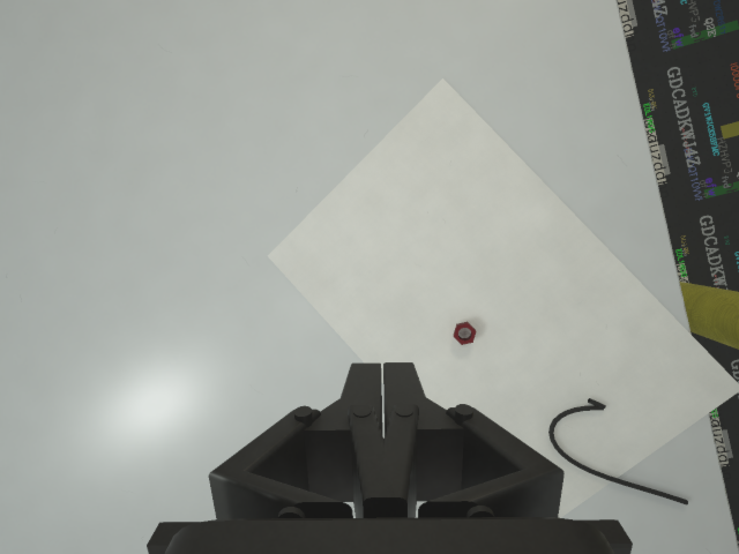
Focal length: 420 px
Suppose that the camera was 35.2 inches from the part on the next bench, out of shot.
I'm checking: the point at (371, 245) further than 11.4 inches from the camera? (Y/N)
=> Y
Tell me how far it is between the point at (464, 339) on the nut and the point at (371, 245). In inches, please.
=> approximately 5.2 inches
